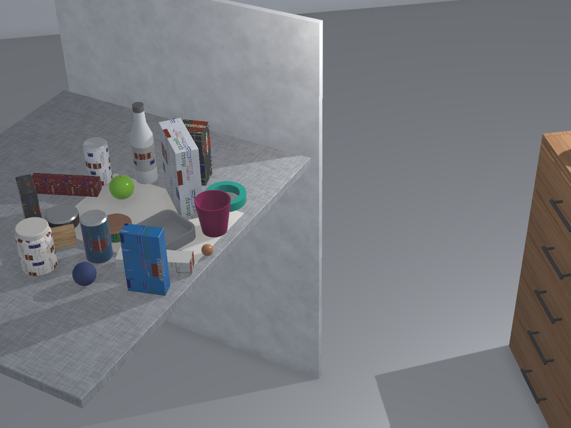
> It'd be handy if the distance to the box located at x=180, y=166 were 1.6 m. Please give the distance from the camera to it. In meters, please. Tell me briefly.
The box located at x=180, y=166 sits about 2.44 m away.
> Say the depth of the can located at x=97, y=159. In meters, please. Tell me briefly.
The depth is 2.61 m.
